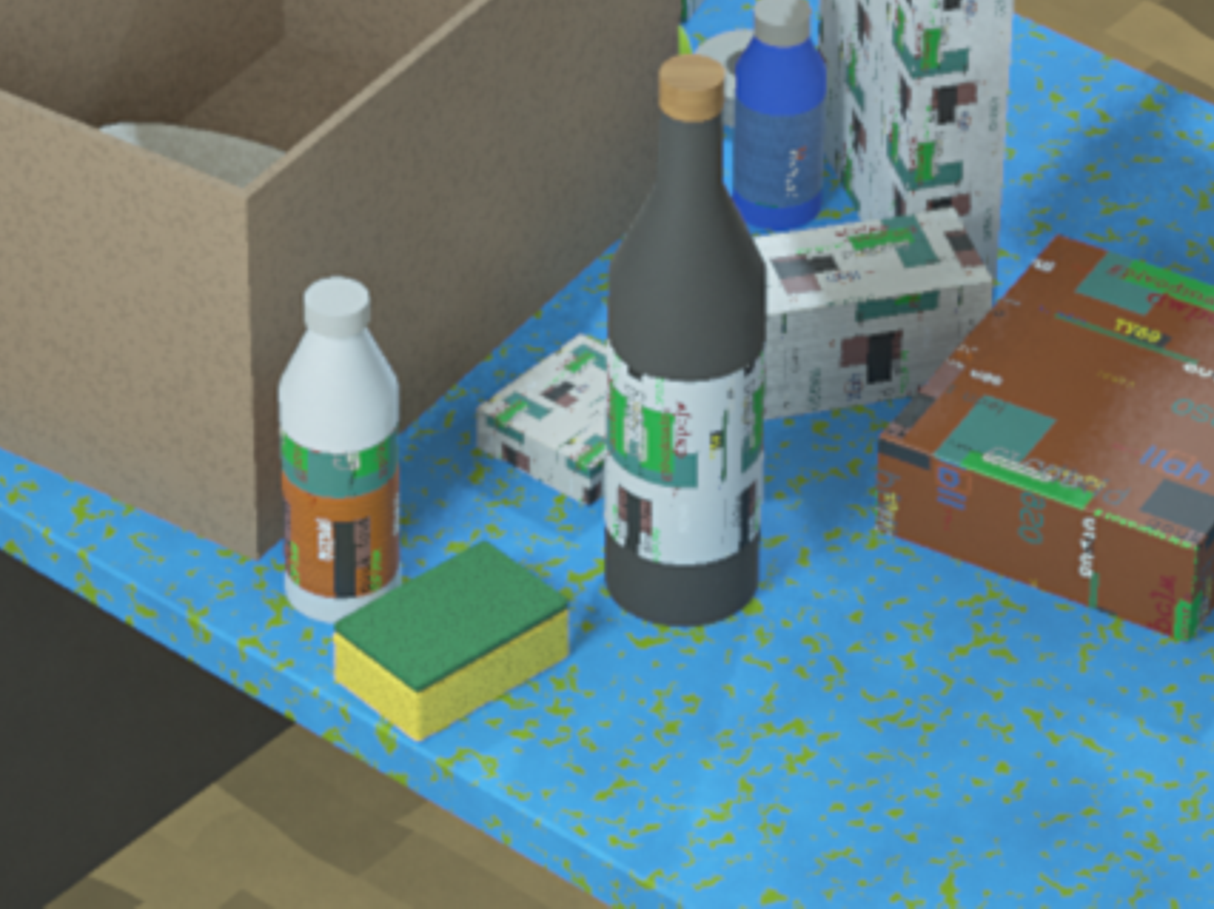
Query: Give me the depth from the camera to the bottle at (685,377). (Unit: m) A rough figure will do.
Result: 2.8 meters
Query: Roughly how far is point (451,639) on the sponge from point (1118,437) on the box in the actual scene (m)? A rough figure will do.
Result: 0.3 meters
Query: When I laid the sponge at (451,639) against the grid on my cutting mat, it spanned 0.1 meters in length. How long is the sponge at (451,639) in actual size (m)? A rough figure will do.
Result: 0.1 meters
